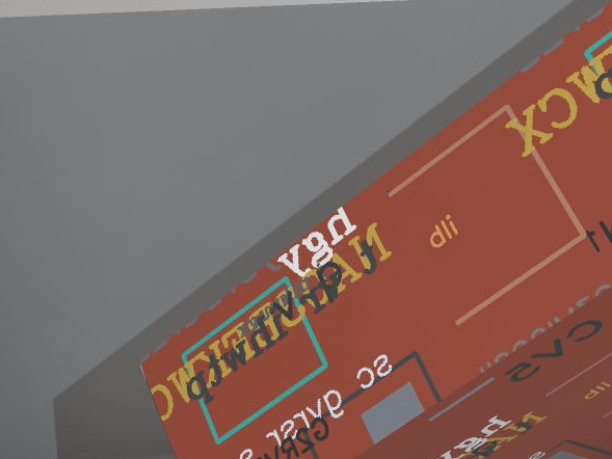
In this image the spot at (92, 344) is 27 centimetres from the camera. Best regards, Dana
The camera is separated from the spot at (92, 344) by 27 centimetres.
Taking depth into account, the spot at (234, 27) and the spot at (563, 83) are 7.1 centimetres apart.
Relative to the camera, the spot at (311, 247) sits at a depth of 18 centimetres.
